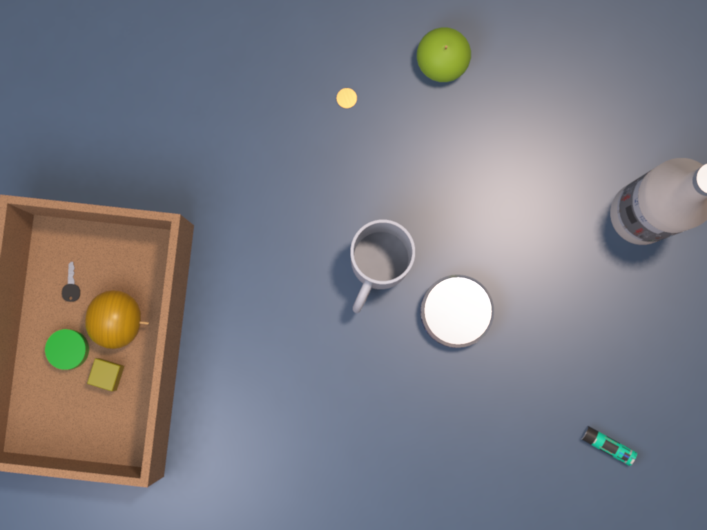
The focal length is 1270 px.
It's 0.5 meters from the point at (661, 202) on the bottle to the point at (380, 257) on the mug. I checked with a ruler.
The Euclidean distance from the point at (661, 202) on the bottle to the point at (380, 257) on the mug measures 0.5 meters.
